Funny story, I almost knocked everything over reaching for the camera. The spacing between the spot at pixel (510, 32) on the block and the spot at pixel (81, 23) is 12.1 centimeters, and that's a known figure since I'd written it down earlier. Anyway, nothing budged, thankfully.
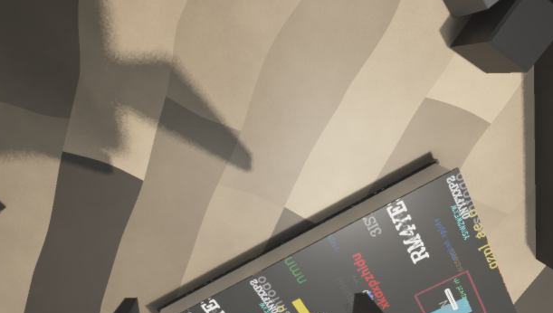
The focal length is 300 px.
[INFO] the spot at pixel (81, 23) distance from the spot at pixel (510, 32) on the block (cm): 12.1
